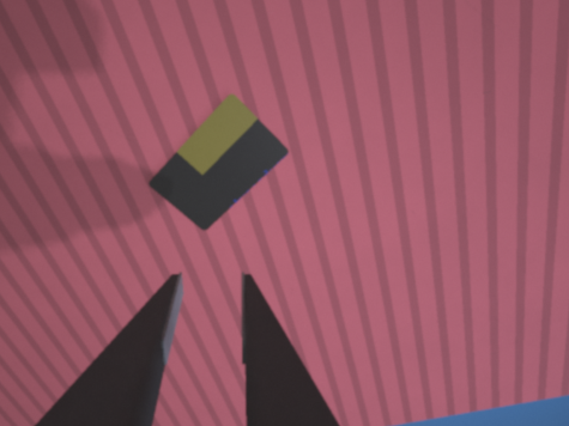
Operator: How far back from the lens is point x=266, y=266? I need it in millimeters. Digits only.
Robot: 255
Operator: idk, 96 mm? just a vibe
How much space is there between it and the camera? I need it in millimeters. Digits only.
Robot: 255
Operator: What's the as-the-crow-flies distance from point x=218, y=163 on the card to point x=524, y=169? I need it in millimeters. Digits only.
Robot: 206
